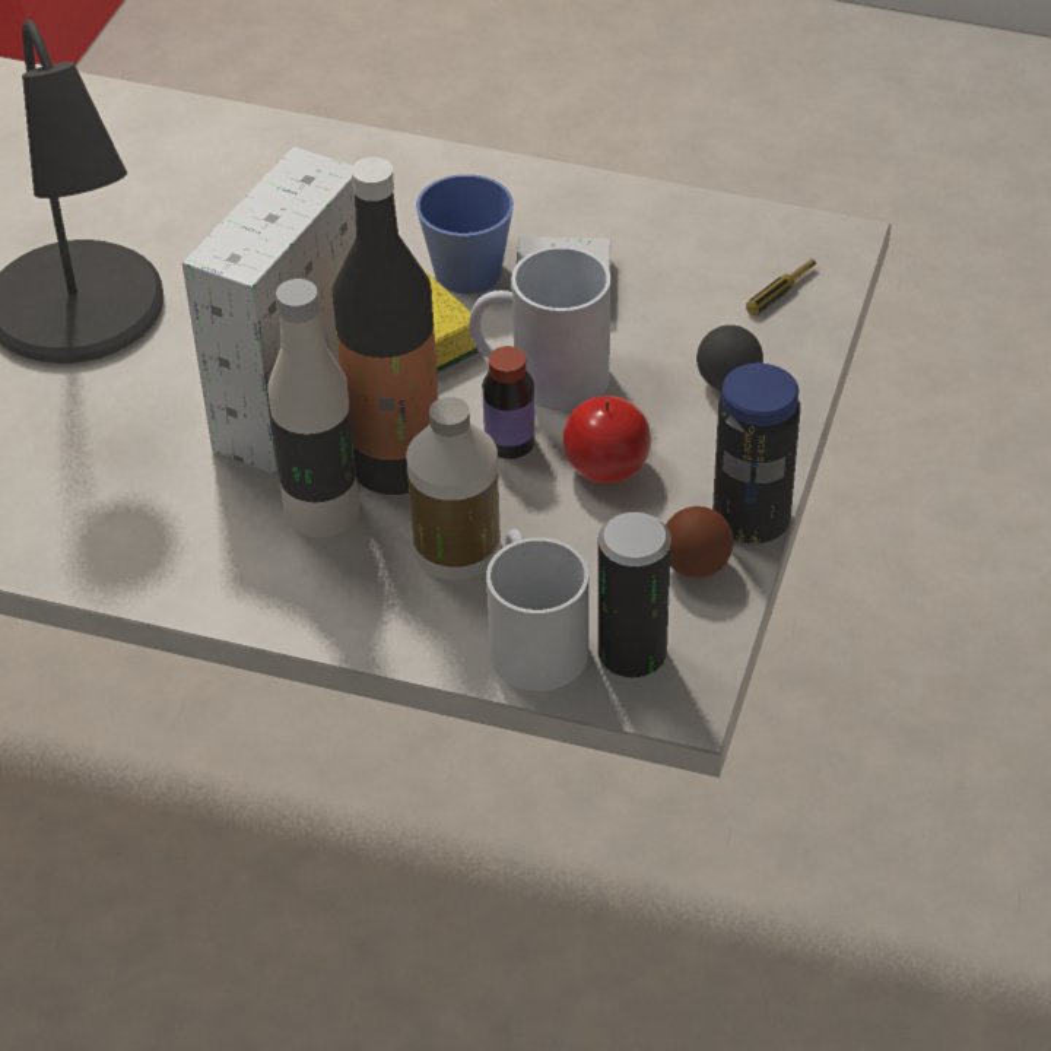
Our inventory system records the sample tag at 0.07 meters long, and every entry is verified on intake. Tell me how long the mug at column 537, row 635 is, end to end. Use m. Somewhere around 0.11 meters.
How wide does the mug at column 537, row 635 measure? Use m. That'd be about 0.07 meters.
